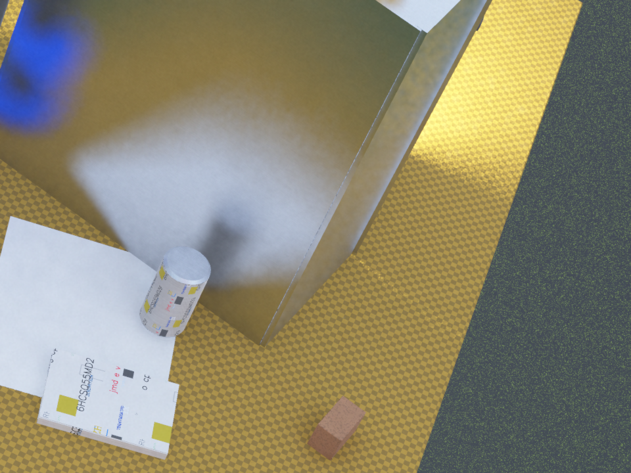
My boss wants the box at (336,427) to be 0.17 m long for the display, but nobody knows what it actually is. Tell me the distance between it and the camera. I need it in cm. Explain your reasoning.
Real size ≈ 8.0 cm
Endpoints: (317, 451), (354, 405)
Apparent size = sqrt((354 - 317)^2 + (451 - 405)^2) = 59 px
Focal length ≈ 2470 px
Depth = focal length * real size / apparent size = 2470 * 8.0 / 59 = 334.9 cm
